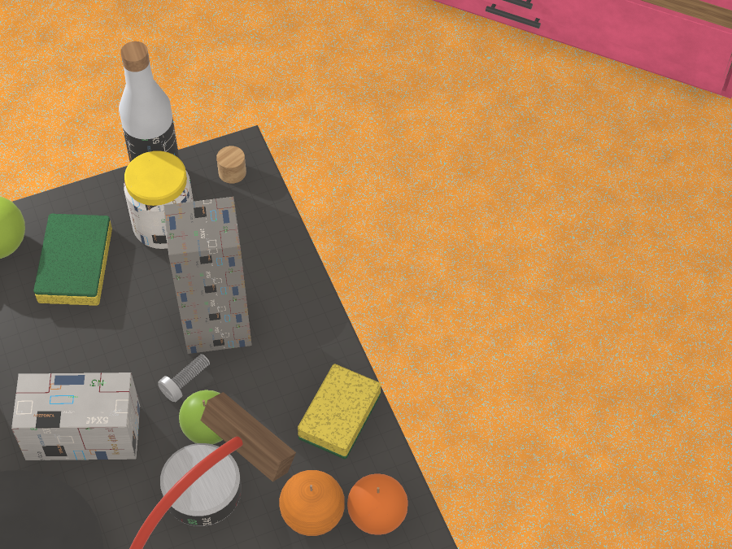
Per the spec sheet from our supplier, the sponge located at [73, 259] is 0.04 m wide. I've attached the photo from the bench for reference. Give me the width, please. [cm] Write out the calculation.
True size ~ 4.0 cm (given)
No estimate is needed, so the answer is 4.0 cm.
